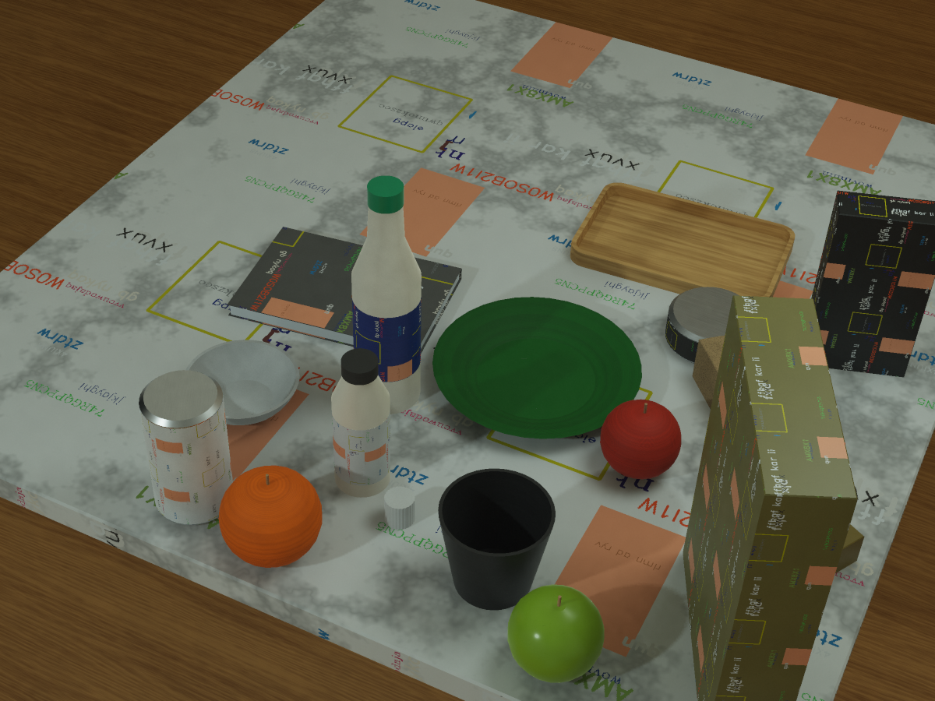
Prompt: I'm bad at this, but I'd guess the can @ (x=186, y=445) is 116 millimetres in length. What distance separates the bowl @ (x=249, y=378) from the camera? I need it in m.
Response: 1.355 metres

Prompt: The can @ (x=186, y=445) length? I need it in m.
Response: 0.133 metres

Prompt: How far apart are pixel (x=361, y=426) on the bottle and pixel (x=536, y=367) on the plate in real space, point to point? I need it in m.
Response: 0.239 metres

